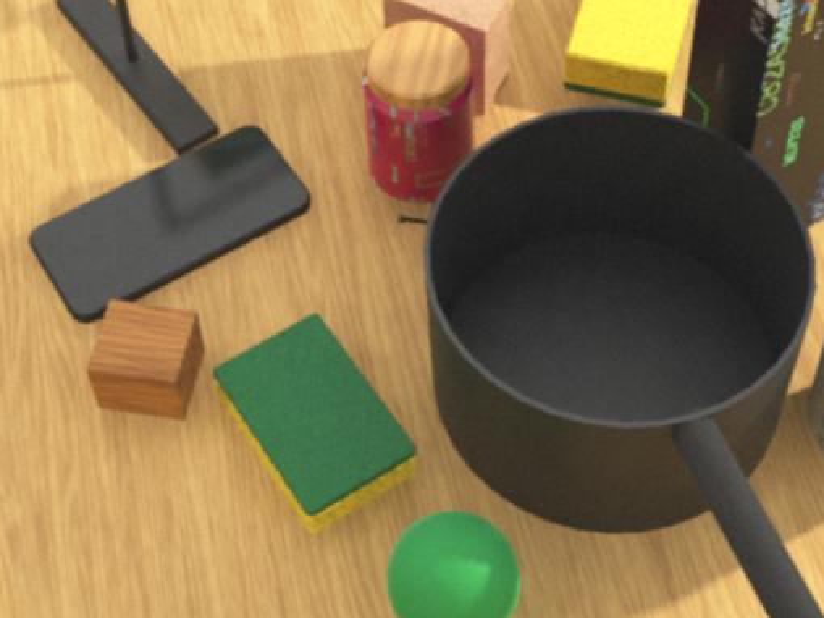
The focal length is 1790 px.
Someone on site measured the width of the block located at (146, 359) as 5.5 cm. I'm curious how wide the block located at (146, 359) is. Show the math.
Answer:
Physical size = 5.5 cm (given)
No estimate is needed, so the answer is 5.5 cm.
